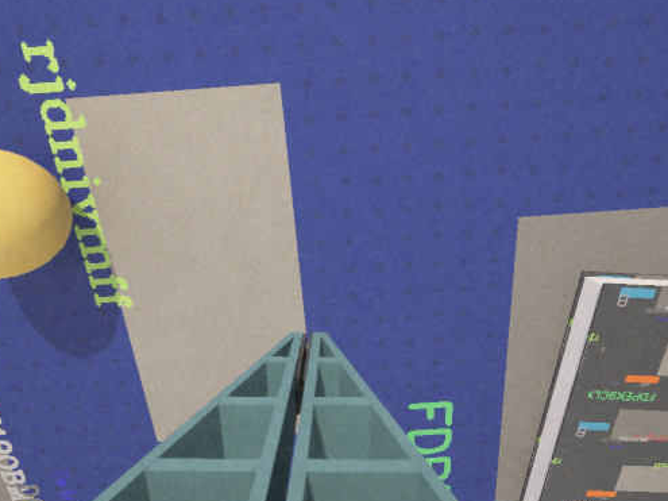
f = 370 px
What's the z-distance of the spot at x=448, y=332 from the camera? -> 16.3 cm
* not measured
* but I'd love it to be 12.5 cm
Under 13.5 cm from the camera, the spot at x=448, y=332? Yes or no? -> no
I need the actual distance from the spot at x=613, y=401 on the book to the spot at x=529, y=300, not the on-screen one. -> 5.6 cm
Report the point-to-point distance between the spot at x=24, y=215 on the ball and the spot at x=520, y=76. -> 16.9 cm
